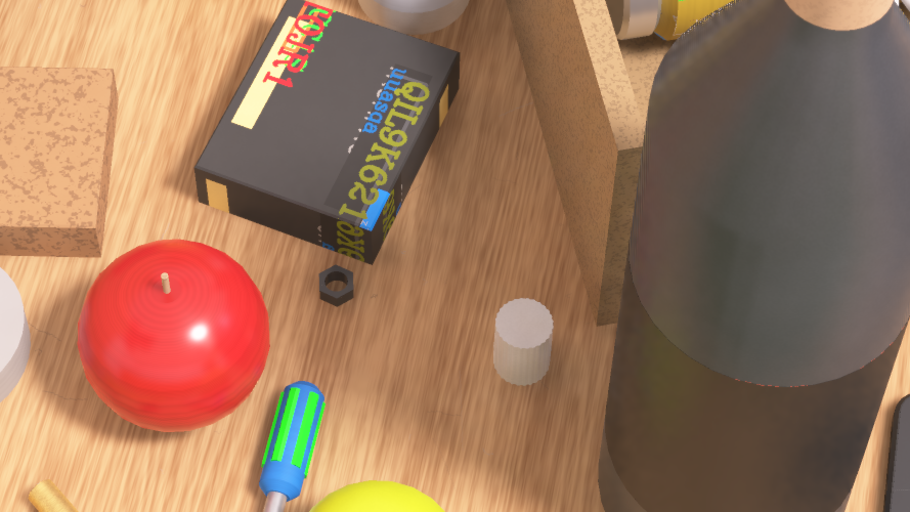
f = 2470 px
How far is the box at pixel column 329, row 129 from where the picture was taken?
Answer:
around 94.8 centimeters
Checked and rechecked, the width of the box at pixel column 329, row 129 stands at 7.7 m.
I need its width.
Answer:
It looks closer to 7.7 centimeters, so I'd double-check that 7.7 m.
